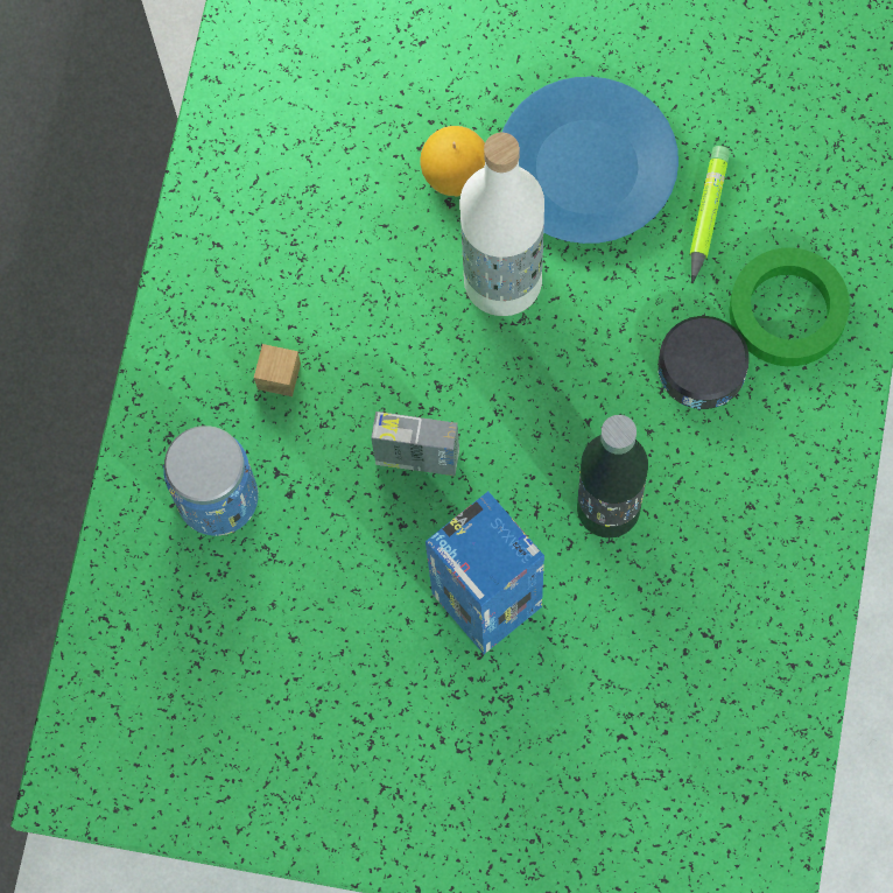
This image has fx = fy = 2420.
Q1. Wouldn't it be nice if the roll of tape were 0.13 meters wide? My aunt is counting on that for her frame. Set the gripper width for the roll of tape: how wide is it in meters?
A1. The span of the roll of tape from edge to edge is 0.11 meters.

